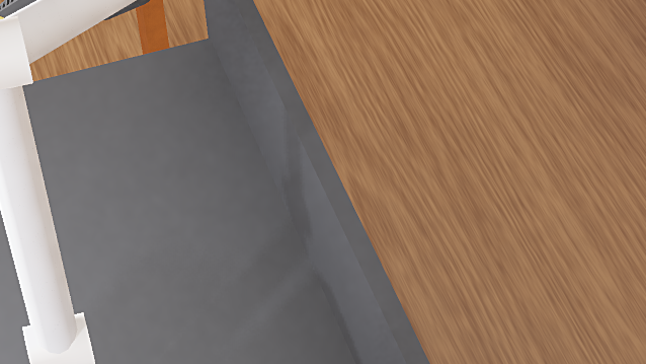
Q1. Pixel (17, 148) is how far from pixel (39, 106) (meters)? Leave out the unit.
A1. 0.74

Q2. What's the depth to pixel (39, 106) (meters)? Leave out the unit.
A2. 2.06

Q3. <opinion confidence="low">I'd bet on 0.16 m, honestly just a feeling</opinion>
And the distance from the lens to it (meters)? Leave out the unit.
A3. 2.06

